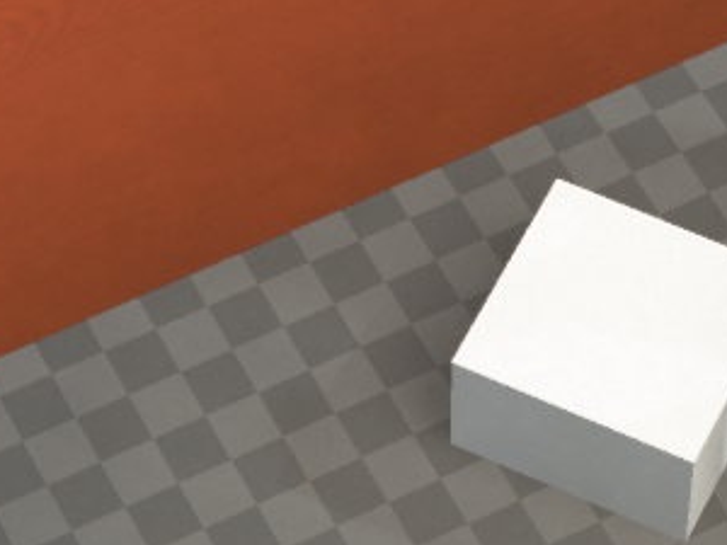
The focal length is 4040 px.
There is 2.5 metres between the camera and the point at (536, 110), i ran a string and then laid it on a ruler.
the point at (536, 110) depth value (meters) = 2.5
